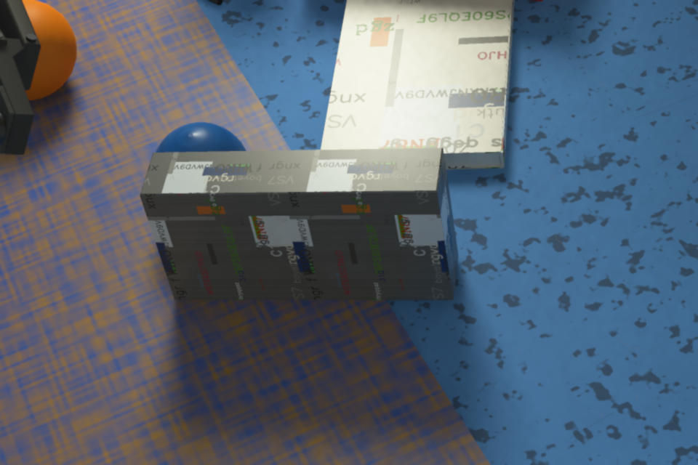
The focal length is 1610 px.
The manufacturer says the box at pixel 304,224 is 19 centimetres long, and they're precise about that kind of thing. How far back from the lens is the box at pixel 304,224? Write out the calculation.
Actual span ≈ 19.0 cm, as given
Edges: (150, 228), (453, 223)
Span in pixels = √((453 - 150)² + (228 - 223)²) = 303 px
Depth = focal length · actual span / span in pixels = 1610 · 19.0 / 303 = 101.0 cm
